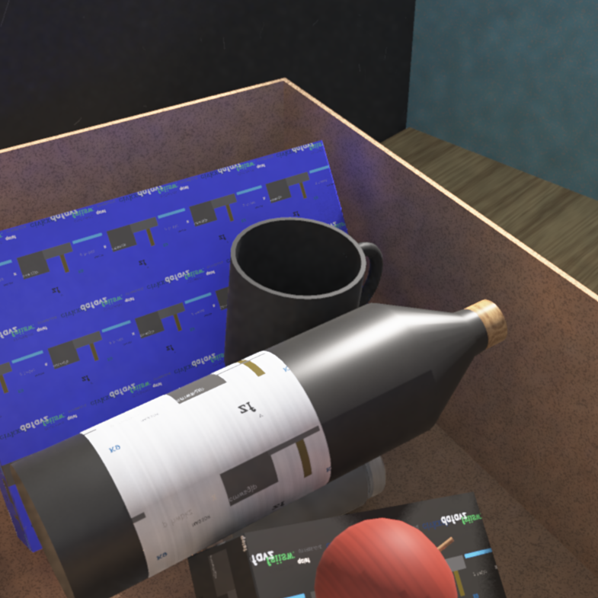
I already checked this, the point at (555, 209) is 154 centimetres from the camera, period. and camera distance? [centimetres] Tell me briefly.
154 centimeters, going by the figure you gave.
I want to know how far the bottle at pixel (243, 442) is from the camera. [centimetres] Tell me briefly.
72.1 centimeters.
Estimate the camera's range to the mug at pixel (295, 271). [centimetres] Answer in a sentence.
The depth is 97.8 centimeters.
